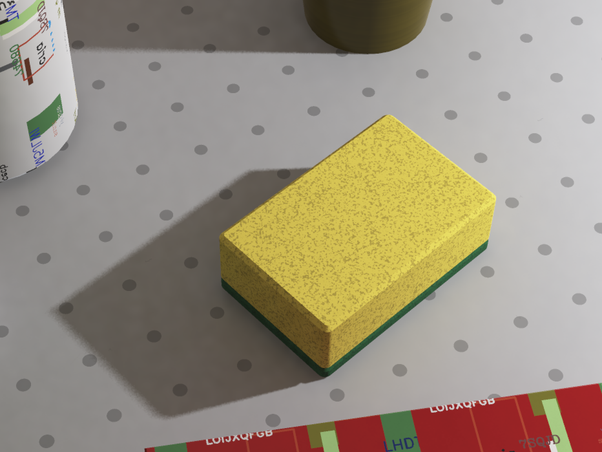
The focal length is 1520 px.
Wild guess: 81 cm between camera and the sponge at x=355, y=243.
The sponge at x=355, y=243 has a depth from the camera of 63 cm.
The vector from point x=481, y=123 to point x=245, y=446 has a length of 22 cm.
